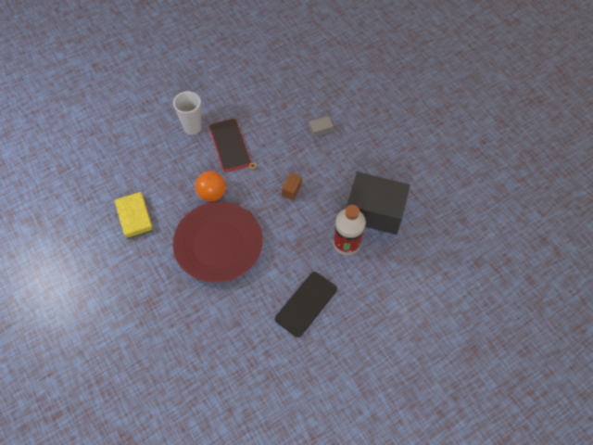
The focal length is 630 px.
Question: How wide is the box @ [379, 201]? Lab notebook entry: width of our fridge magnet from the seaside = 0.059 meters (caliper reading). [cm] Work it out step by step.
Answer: Distance from the camera: about 143.3 cm
Edges: (350, 196), (403, 209)
Size in pixels = sqrt((403 - 350)^2 + (209 - 196)^2) = 55 px
Actual size = distance from the camera * size in pixels / focal length = 143.3 * 55 / 630 = 12.5 cm
